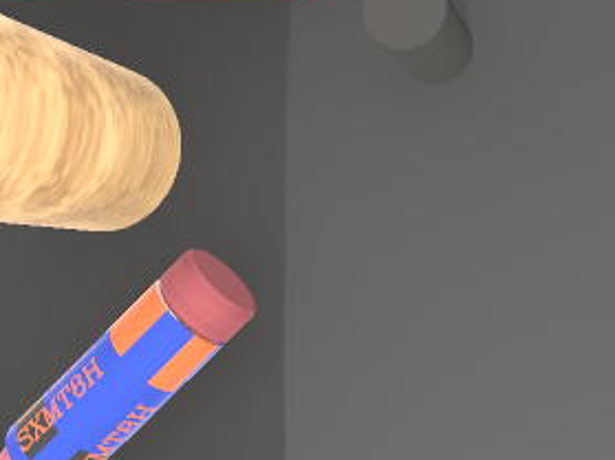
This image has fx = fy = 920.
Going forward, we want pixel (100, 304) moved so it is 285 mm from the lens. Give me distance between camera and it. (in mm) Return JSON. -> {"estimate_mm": 210}
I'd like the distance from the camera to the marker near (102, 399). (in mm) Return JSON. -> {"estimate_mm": 188}
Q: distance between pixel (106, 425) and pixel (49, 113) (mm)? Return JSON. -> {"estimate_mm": 65}
